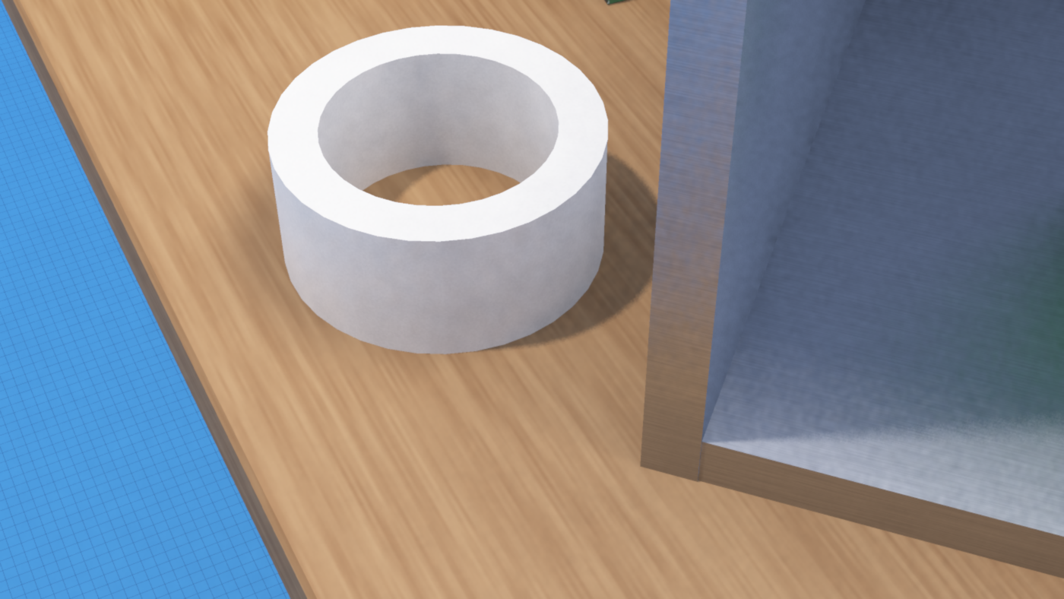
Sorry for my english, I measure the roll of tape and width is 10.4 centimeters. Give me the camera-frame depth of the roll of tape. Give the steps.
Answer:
Real size ≈ 10.4 cm (given)
Edge pixels: (274, 190), (605, 190)
Apparent size = 605 - 274 = 331 px
Focal length ≈ 1700 px
Depth = focal length * real size / apparent size = 1700 * 10.4 / 331 = 53.4 cm
